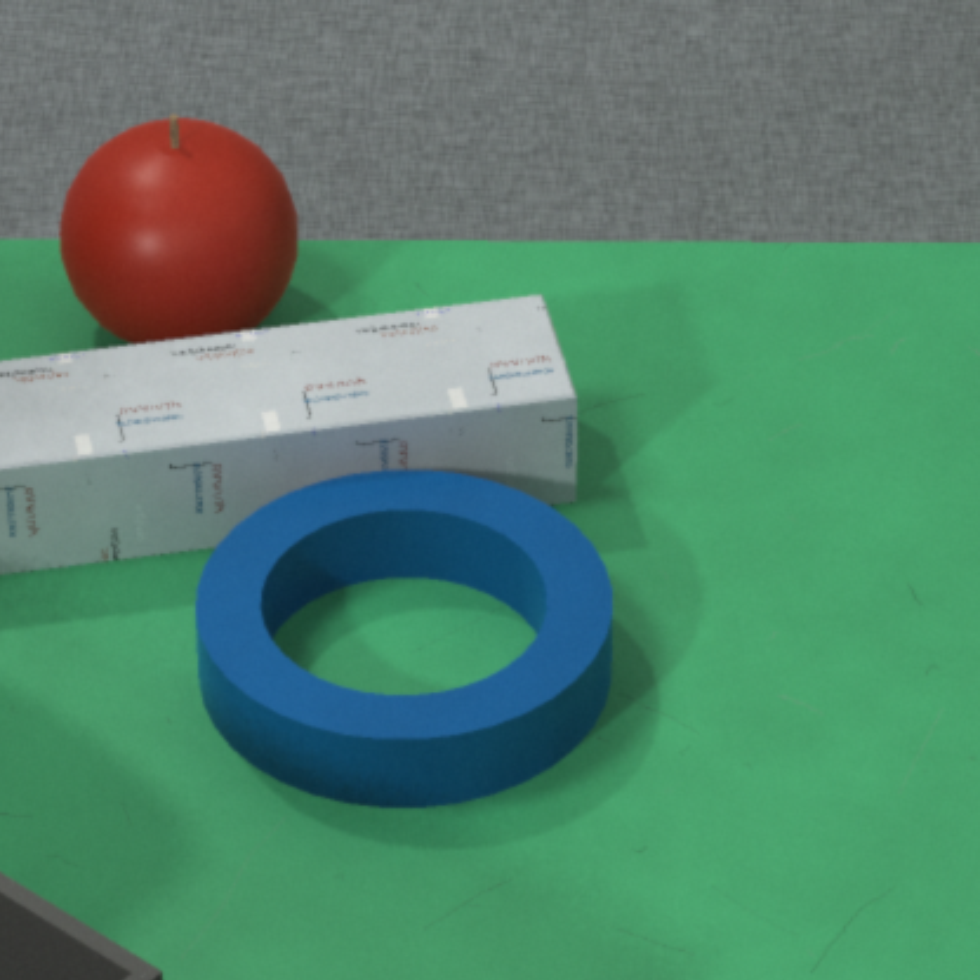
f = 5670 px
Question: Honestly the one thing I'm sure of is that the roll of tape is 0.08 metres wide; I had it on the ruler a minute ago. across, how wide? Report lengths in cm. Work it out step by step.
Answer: Physical size ≈ 8.0 cm (from the question)
No estimate is needed, so the answer is 8.0 cm.
